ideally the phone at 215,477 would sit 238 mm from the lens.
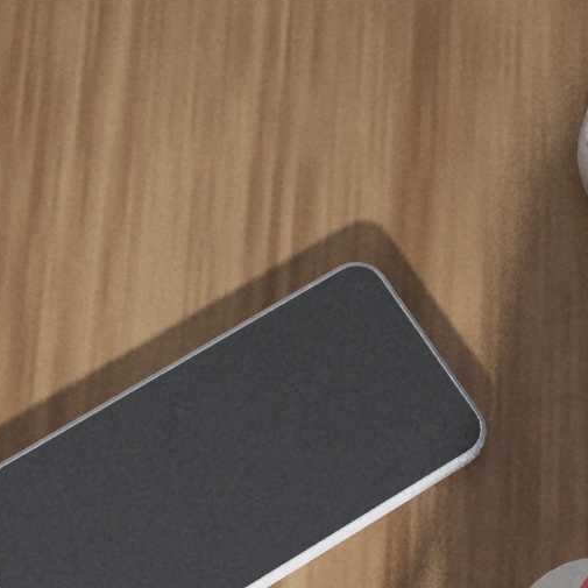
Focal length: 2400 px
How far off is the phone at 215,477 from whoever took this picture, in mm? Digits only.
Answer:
738
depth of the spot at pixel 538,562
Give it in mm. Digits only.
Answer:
740
